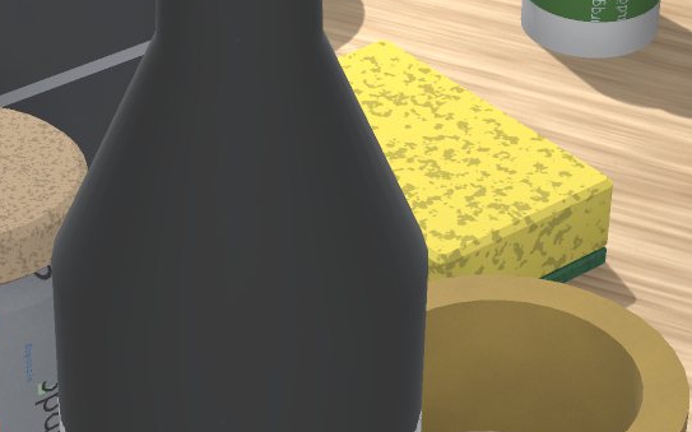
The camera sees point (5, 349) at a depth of 0.63 m.
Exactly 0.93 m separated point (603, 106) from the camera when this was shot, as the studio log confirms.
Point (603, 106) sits 0.93 m from the camera.
